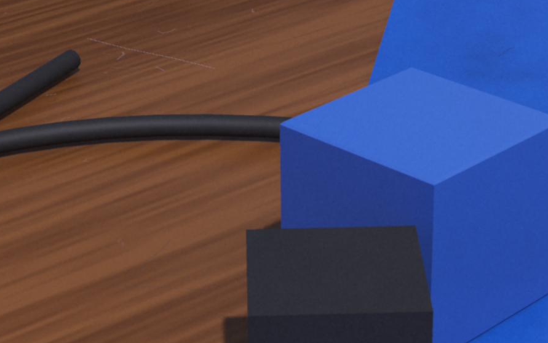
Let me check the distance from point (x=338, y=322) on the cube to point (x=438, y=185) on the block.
4.8 centimeters
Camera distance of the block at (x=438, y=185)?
38.9 centimeters
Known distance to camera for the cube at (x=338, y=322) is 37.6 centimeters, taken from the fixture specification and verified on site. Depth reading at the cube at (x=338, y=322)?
37.6 centimeters
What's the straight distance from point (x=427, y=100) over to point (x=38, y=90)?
17.9 centimeters
